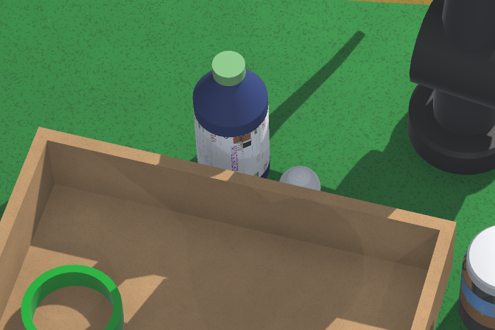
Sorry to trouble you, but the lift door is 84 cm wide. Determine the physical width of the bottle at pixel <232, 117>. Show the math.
Depth ≈ 215.9 cm
Endpoints: (194, 116), (268, 113)
Size in pixels = sqrt((268 - 194)^2 + (116 - 113)^2) = 74 px
Focal length ≈ 2360 px
Actual size = depth * size in pixels / focal length = 215.9 * 74 / 2360 = 6.8 cm
